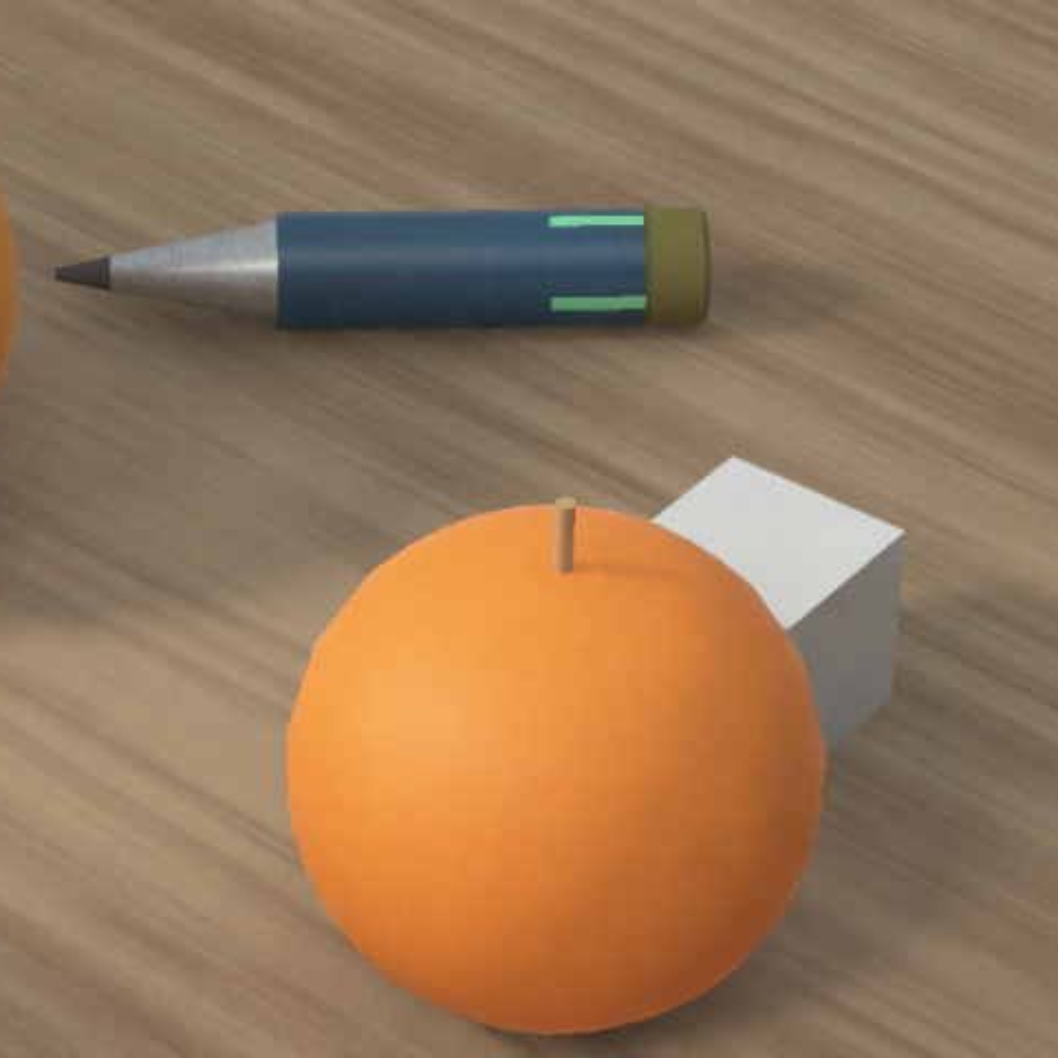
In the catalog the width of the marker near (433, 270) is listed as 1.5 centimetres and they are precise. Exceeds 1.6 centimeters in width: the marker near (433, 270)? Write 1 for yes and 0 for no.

0

